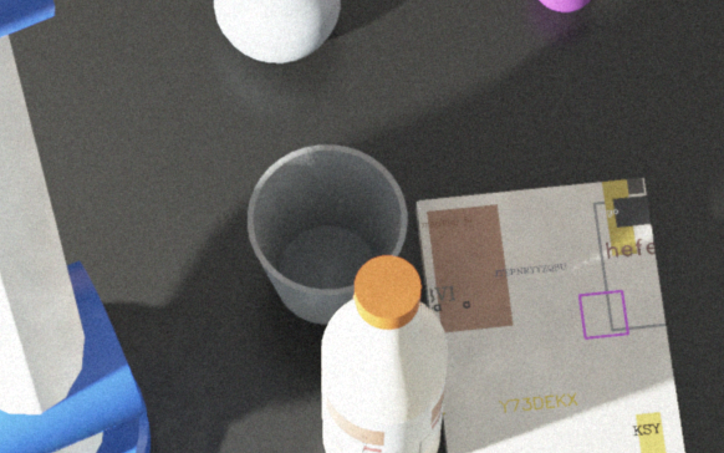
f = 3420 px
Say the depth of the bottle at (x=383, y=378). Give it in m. 1.6
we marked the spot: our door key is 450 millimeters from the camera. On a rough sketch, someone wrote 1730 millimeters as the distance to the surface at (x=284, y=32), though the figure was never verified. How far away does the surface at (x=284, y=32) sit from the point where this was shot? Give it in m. 1.78
